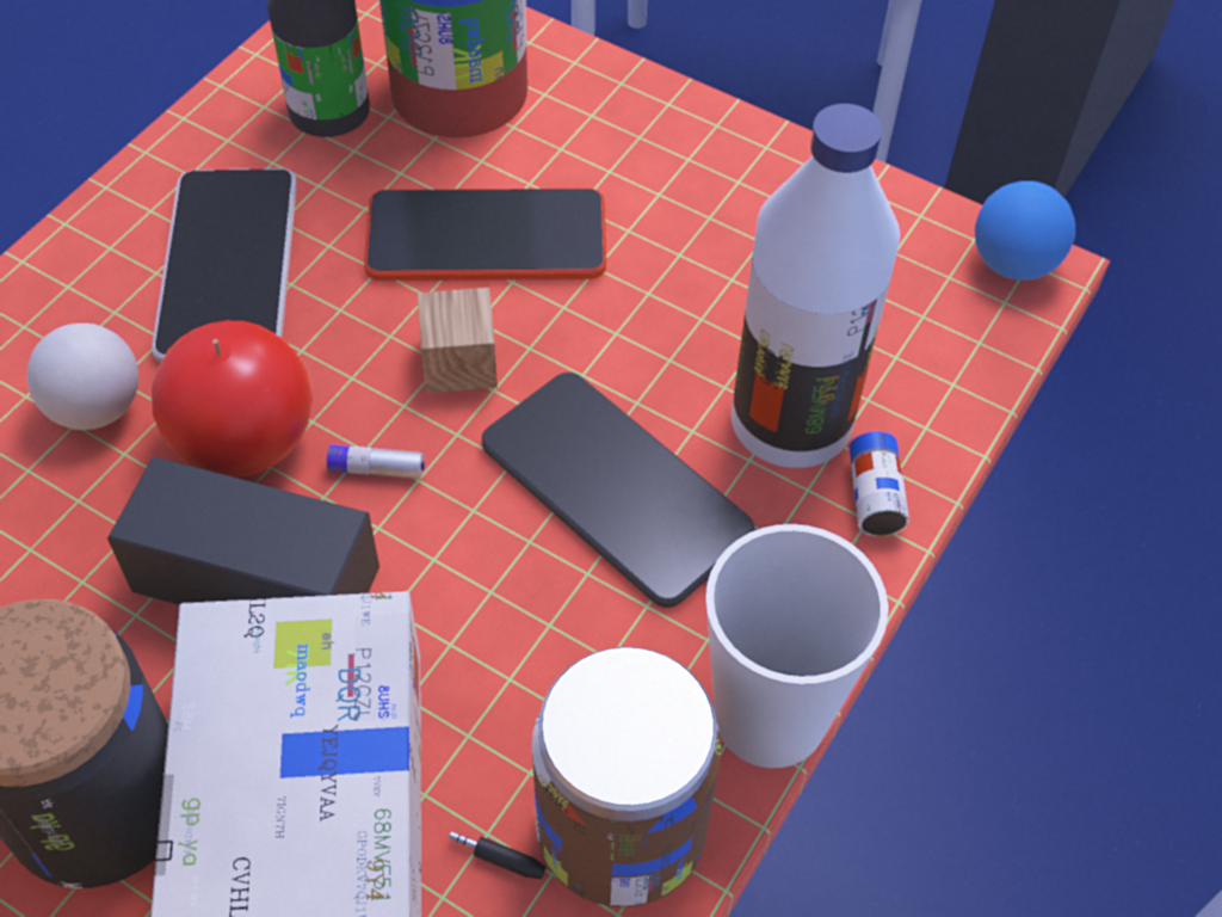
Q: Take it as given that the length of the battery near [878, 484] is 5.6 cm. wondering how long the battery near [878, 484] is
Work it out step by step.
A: Real span = 5.6 cm (given)
So the length is 5.6 cm.
